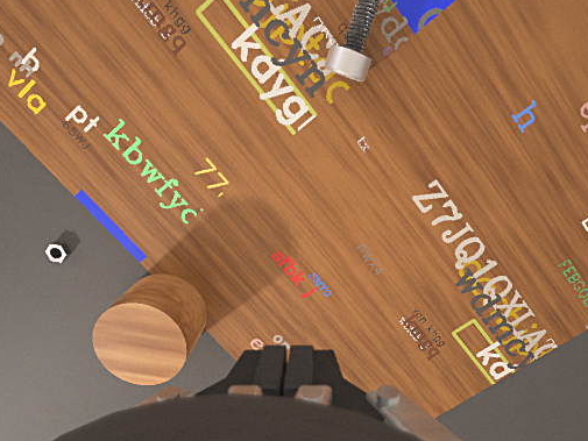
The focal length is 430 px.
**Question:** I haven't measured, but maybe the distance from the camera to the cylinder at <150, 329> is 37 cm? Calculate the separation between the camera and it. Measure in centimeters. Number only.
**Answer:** 20.9

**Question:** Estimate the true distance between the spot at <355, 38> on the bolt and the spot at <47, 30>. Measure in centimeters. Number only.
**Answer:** 14.2

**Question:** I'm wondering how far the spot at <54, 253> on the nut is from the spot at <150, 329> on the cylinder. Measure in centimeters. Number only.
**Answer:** 7.6

